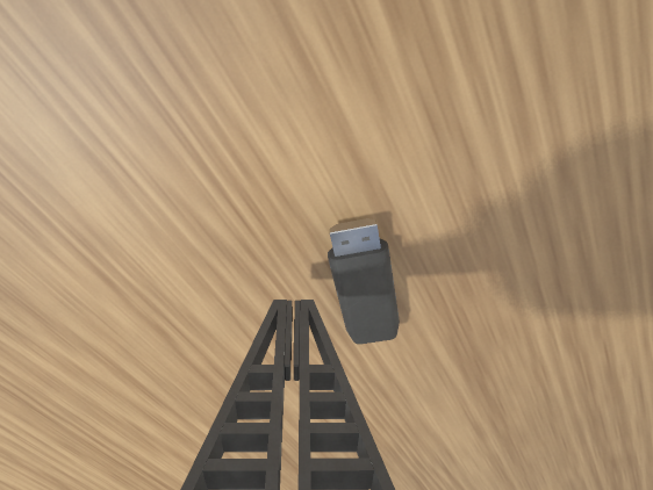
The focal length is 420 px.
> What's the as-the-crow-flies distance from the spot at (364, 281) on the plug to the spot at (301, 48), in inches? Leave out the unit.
2.7
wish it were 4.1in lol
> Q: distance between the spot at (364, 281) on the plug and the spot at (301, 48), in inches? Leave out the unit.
2.7
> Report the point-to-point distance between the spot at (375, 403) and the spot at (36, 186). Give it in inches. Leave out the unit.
5.9
